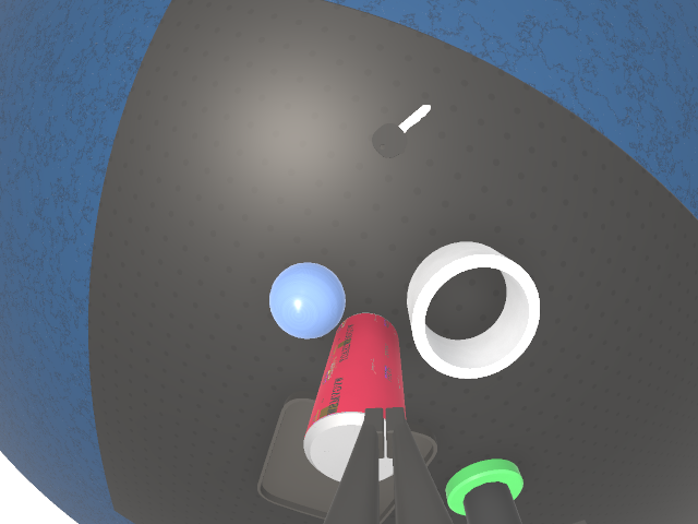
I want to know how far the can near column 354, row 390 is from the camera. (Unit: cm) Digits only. 16.1
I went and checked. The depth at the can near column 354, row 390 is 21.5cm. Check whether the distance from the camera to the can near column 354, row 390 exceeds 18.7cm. Yep.
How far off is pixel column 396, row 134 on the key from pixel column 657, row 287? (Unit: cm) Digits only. 40.5
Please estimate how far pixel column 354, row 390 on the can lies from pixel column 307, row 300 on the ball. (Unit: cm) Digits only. 9.7
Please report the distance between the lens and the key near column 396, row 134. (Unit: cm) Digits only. 31
